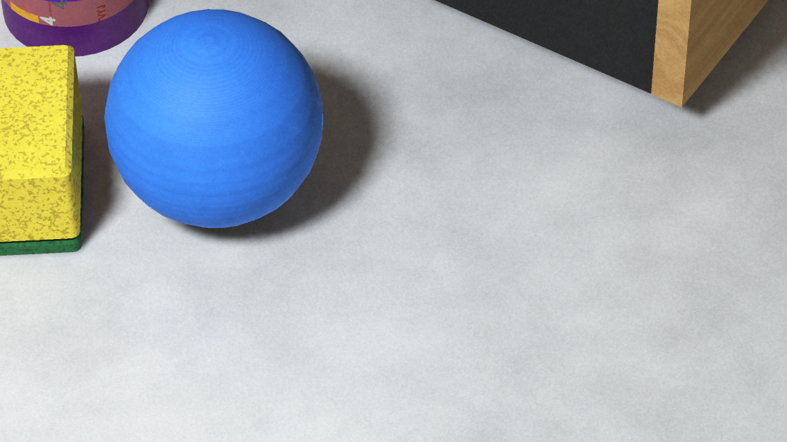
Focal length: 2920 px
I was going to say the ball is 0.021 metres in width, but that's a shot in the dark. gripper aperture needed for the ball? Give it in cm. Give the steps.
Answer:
Distance from the camera: about 95.6 cm
Endpoints: (117, 166), (311, 69)
Span in pixels = sqrt((311 - 117)^2 + (166 - 69)^2) = 217 px
True span = distance from the camera * span in pixels / focal length = 95.6 * 217 / 2920 = 7.1 cm
